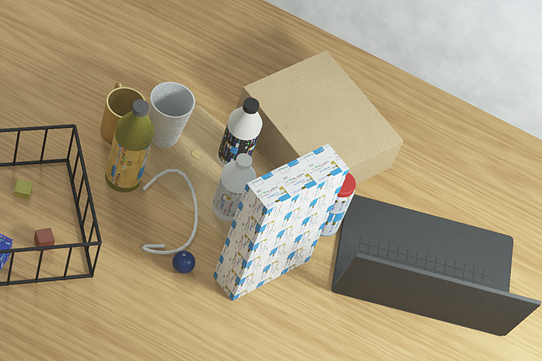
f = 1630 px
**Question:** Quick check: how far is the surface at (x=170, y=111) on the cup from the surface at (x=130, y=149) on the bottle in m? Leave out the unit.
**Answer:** 0.22

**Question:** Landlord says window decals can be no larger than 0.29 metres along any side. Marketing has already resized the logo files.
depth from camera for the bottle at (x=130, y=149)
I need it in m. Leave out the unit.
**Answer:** 2.97

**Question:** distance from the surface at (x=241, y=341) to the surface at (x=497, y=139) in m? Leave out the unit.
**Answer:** 0.77

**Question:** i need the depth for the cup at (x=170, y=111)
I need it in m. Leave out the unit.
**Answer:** 3.17

